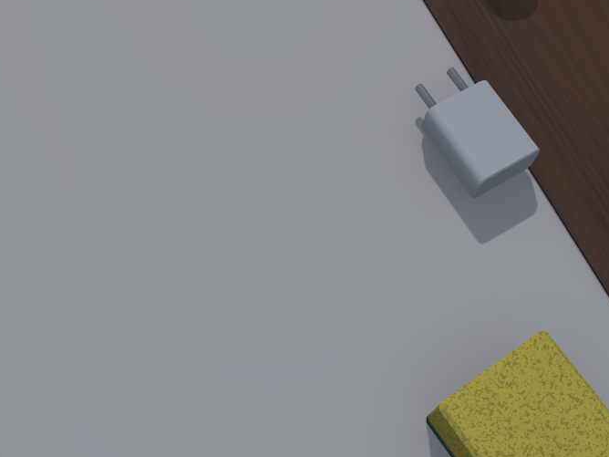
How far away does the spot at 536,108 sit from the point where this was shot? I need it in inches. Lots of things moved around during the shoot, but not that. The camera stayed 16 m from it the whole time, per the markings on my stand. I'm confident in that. About 16.1 inches, going by the photo. Is 16 m a typo?
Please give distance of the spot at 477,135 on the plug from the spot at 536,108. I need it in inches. About 2 inches.
